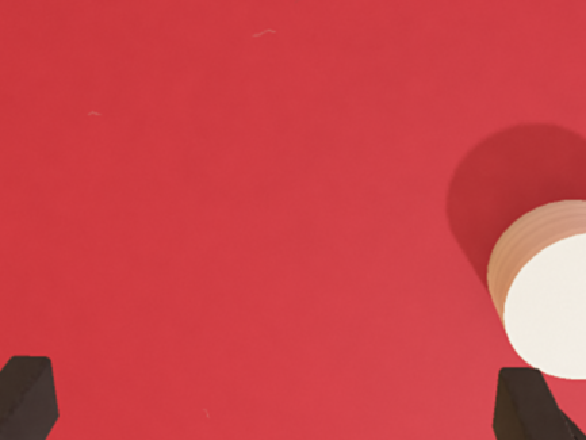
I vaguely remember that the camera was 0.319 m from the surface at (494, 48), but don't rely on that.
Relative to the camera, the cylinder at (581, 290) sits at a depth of 0.173 m.
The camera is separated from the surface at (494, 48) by 0.169 m.
